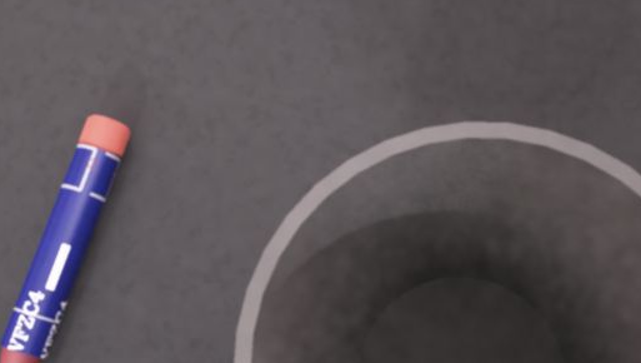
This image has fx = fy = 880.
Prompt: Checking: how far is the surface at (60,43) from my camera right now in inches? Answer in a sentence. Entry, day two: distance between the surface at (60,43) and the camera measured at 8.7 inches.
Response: The depth is 8.7 inches.

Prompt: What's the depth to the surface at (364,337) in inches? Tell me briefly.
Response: 7.5 inches from the camera.

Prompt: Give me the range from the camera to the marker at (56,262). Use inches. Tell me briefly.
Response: Depth: 7.7 inches.

